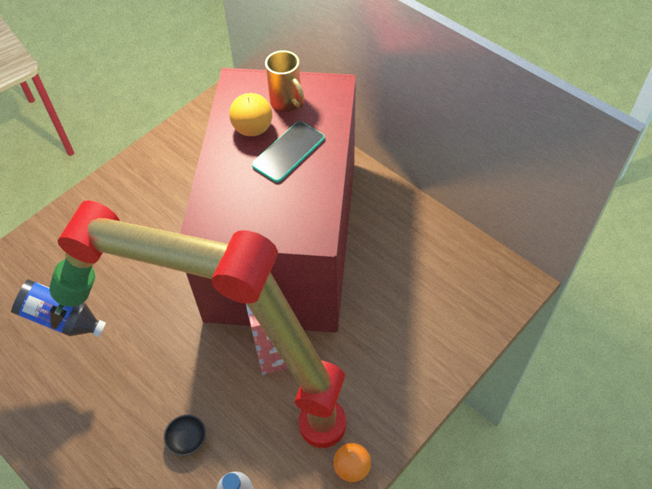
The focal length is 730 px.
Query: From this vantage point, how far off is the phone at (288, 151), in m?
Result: 1.43 metres, roughly.
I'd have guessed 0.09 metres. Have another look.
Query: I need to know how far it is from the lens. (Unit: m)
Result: The phone at (288, 151) sits about 1.43 metres away.
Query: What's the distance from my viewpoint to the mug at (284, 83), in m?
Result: 1.43 metres or so.
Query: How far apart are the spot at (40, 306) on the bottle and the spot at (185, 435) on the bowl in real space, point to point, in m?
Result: 0.37 metres or so.
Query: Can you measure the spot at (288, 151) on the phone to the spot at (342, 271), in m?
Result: They're about 0.29 metres apart.
